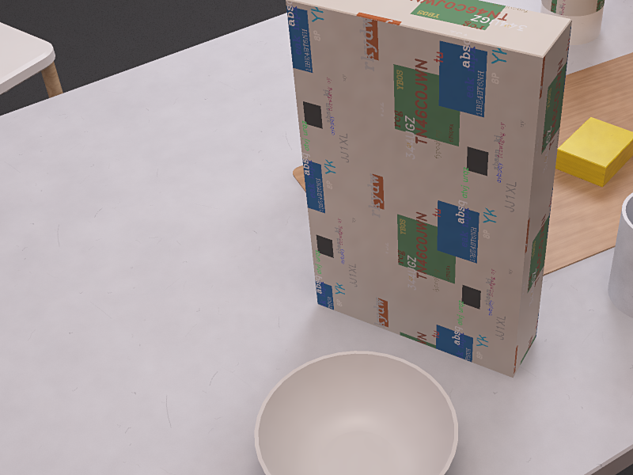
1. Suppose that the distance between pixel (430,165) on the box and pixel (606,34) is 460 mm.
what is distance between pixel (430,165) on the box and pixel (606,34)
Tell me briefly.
Based on your figure, 460 mm.
